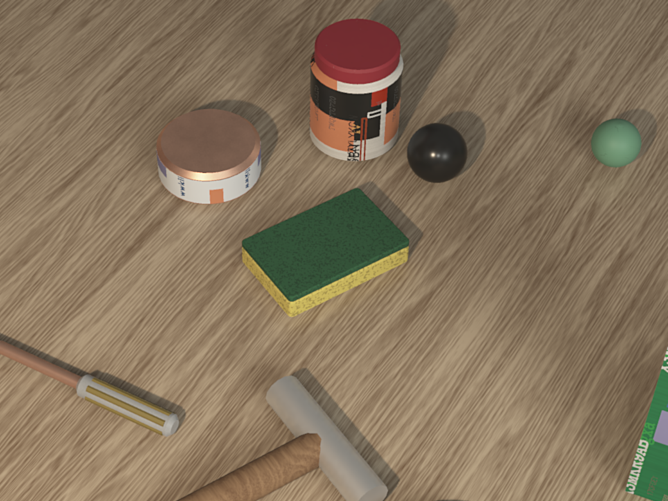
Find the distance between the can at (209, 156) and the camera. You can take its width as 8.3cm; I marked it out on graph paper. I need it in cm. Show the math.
Physical size = 8.3 cm (from the question)
Edges: (157, 156), (260, 156)
Size in the image = 260 - 157 = 103 px
Focal length ≈ 1480 px
Distance = focal length × physical size / size in the image = 1480 × 8.3 / 103 = 119.3 cm
